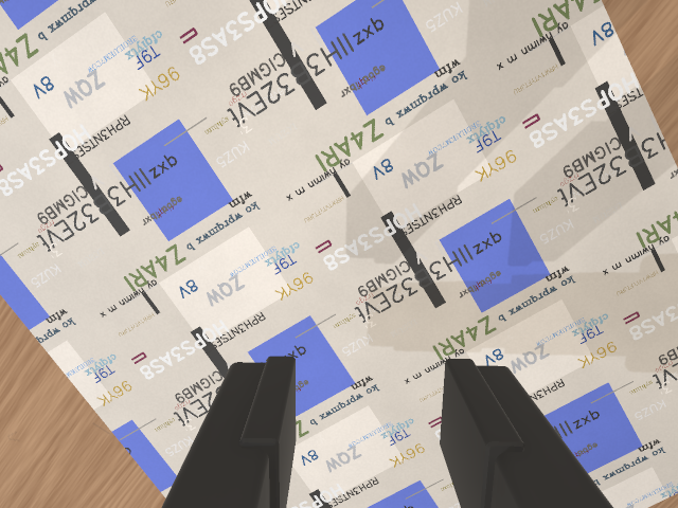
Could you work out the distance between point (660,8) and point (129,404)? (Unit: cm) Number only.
21
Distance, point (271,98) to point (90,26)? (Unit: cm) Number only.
6
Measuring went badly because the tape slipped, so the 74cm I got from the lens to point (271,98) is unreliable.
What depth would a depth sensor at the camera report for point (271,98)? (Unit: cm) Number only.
15
